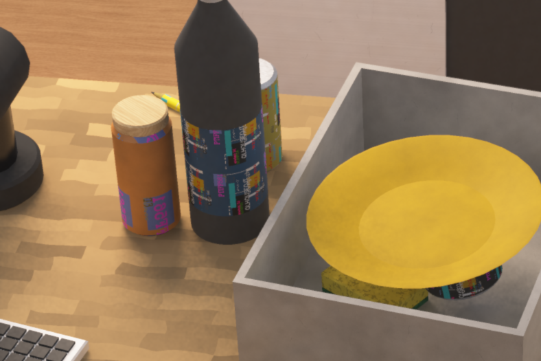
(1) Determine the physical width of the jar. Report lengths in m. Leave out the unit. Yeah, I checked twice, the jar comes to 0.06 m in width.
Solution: 0.06
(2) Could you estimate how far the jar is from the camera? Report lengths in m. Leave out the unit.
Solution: 2.37
